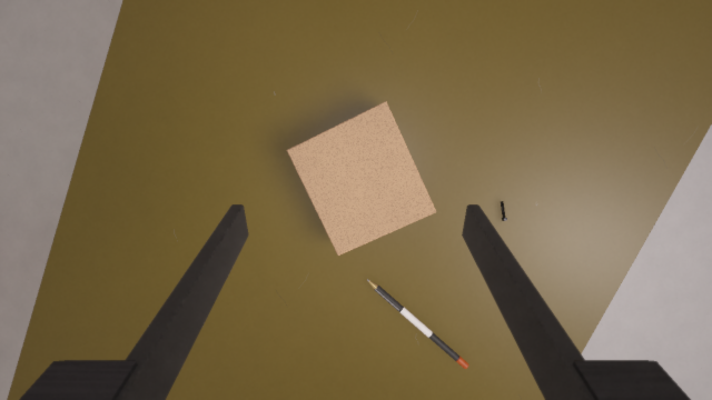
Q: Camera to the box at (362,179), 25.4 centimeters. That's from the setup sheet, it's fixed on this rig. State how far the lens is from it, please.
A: 25.4 centimeters
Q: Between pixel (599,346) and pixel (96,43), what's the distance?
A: about 170.9 centimeters
